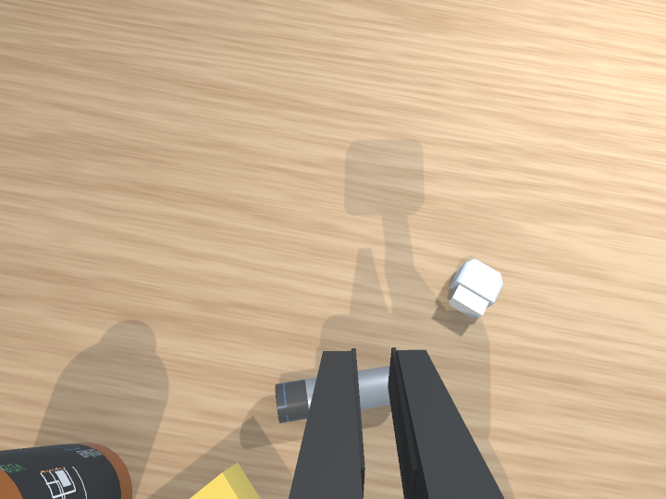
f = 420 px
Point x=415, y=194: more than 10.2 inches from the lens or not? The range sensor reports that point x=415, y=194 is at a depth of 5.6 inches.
Nope
